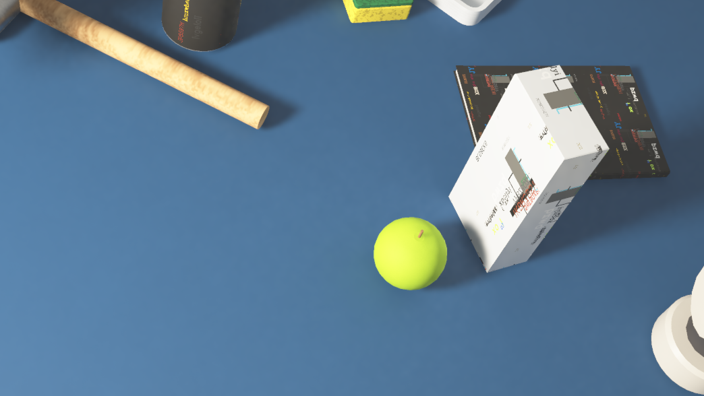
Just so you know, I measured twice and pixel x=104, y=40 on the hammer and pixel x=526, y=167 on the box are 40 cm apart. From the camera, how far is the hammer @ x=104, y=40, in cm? 90.9 cm
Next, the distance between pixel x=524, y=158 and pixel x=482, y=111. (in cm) 19.5 cm
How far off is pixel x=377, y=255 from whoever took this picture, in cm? 83.3 cm
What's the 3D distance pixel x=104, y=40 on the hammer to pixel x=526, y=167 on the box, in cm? 40 cm
